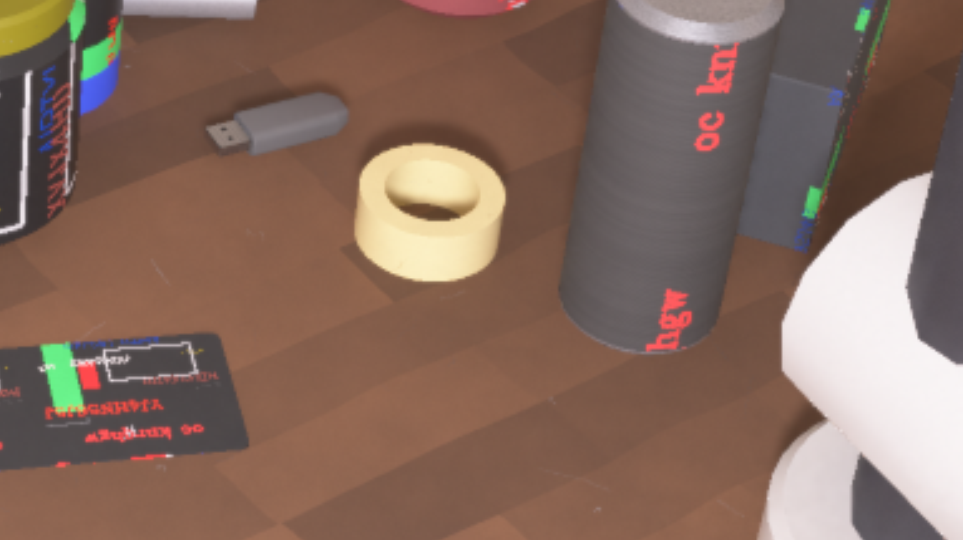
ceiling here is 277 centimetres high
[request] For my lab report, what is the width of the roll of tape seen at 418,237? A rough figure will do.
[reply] It measures about 5 centimetres.
